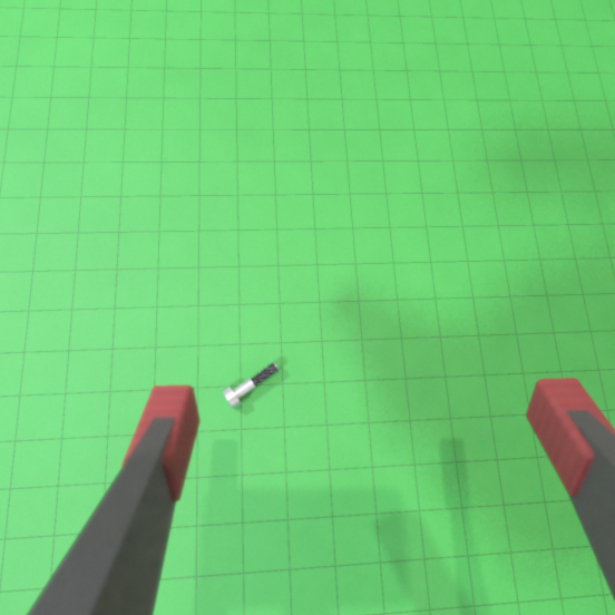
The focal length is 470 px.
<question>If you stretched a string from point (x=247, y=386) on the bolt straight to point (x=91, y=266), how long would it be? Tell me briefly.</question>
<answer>7.3 centimetres</answer>
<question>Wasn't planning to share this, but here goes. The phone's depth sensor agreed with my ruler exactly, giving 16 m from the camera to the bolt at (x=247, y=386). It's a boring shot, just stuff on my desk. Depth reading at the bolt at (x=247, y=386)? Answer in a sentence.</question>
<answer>Roughly 15.7 centimetres. The 16 m figure must have the wrong number or unit.</answer>
